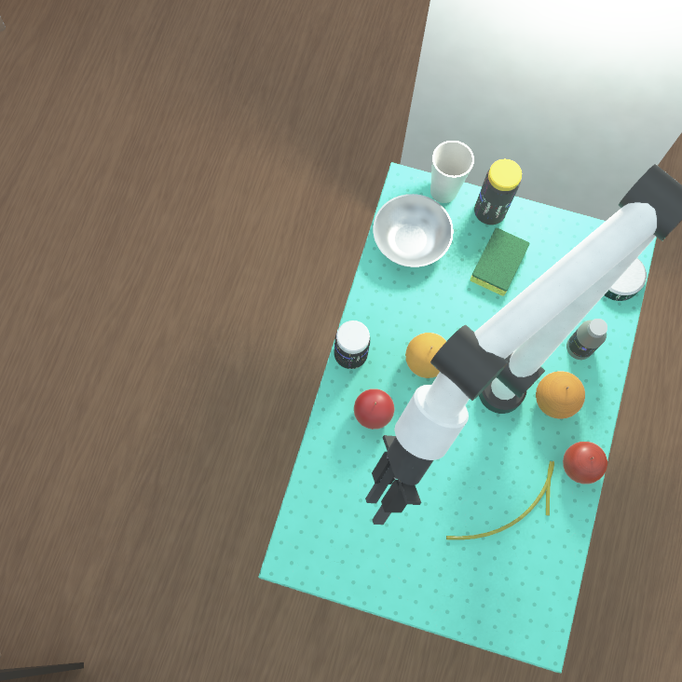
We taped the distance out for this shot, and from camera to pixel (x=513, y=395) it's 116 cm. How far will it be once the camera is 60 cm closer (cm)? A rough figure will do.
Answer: That would be 56 cm.
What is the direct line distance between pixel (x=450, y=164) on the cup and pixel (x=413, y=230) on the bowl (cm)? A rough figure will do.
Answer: It comes to 11 cm.
